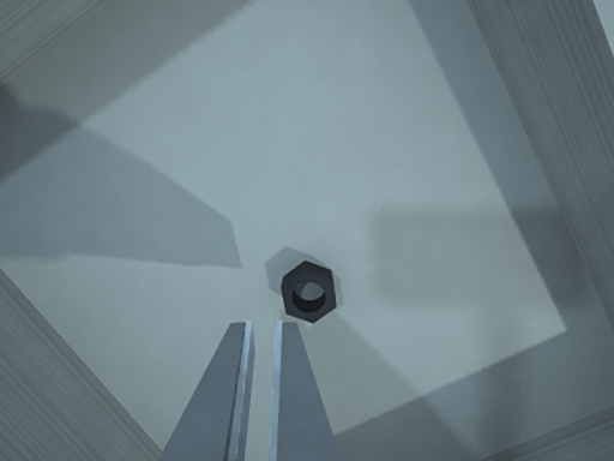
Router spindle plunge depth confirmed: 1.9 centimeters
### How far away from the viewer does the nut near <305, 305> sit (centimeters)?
Its depth is about 16.1 centimeters.

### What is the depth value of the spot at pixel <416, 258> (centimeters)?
Estimated at 15.8 centimeters.

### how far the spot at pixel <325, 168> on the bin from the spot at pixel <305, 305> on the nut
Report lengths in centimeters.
Close to 5.3 centimeters.

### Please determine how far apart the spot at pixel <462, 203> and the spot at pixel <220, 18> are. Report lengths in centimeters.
Approximately 10.5 centimeters.

